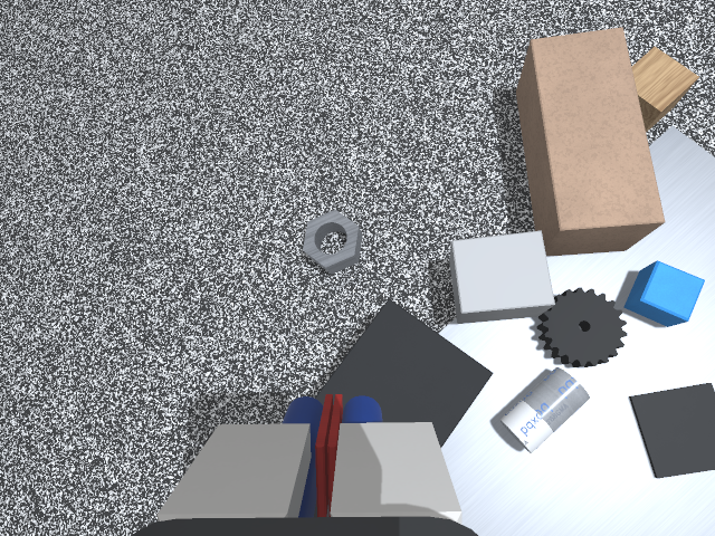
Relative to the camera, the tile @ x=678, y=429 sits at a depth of 28.7 centimetres.
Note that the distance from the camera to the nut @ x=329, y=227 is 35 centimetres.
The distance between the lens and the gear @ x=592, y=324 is 29.6 centimetres.
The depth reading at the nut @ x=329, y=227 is 35 centimetres.
